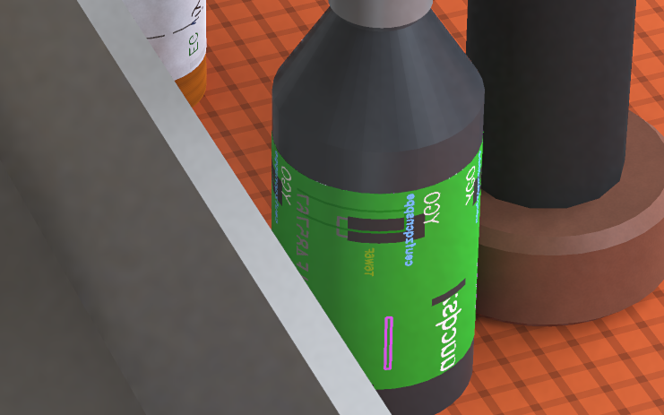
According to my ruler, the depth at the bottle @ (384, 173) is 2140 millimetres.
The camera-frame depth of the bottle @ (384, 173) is 2140 millimetres.
